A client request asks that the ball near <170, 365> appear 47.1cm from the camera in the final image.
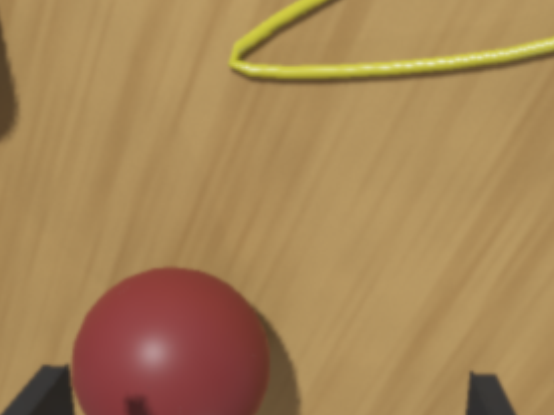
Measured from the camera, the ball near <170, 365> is 17cm away.
